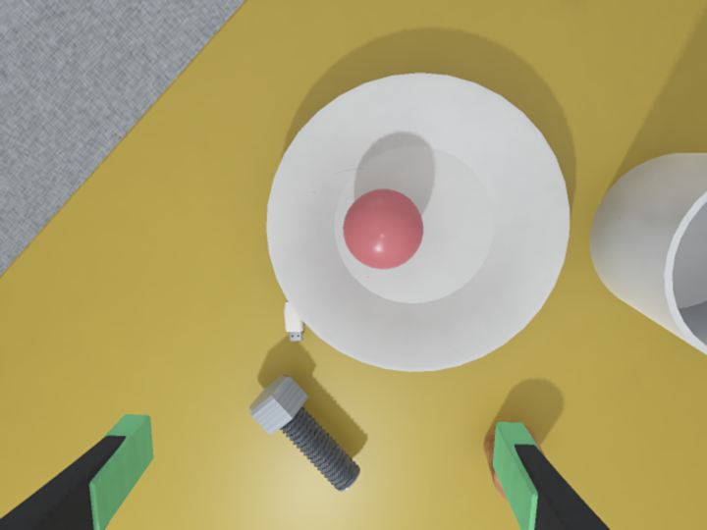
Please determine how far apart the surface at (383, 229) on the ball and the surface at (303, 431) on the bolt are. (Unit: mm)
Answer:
137
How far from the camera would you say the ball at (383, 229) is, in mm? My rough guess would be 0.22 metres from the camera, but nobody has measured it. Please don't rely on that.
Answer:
242
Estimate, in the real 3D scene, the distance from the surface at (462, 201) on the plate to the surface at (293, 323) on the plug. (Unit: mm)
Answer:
123
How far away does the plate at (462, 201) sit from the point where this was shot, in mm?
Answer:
278
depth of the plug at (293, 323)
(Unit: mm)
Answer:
298
